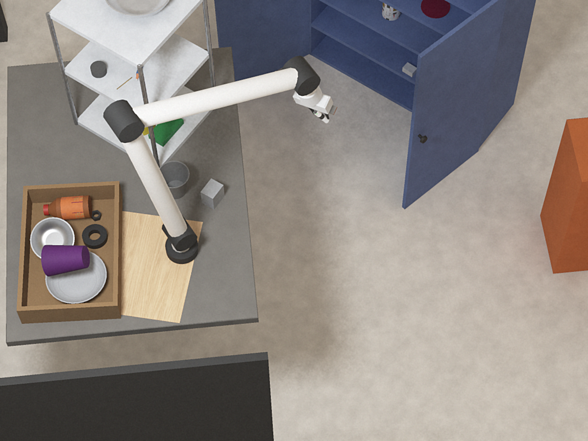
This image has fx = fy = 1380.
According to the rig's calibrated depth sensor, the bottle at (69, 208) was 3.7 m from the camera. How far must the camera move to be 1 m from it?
2.7 m

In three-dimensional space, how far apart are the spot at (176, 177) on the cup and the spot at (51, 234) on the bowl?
0.38 m

